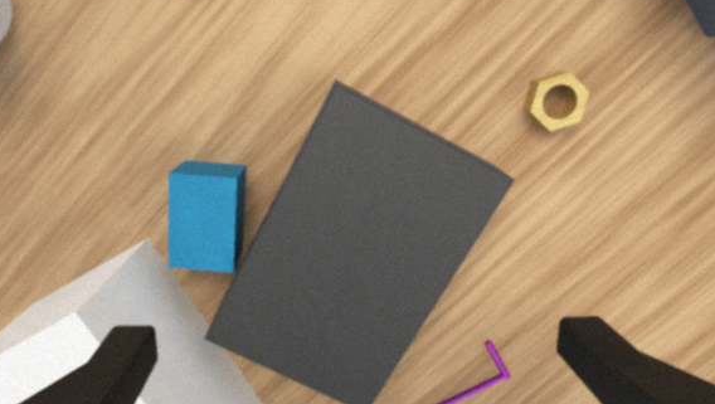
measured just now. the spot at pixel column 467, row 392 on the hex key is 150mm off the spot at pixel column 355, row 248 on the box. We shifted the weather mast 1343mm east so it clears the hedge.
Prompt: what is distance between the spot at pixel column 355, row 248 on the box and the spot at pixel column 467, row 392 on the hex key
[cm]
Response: 15

